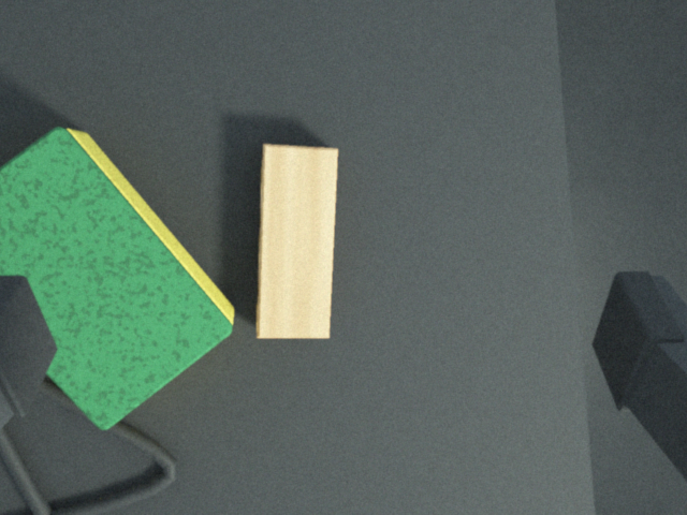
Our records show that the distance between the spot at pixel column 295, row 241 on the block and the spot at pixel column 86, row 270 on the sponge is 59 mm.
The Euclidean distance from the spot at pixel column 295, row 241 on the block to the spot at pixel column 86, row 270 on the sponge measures 59 mm.
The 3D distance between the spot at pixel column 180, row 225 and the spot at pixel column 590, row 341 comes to 851 mm.
